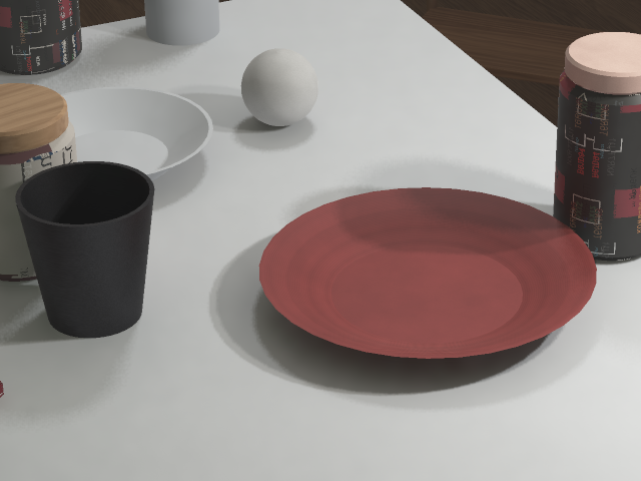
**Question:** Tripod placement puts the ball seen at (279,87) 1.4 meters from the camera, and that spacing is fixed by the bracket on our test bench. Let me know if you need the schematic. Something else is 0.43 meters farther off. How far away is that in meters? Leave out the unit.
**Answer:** 1.83

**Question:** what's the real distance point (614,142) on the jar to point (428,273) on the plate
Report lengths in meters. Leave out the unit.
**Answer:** 0.14

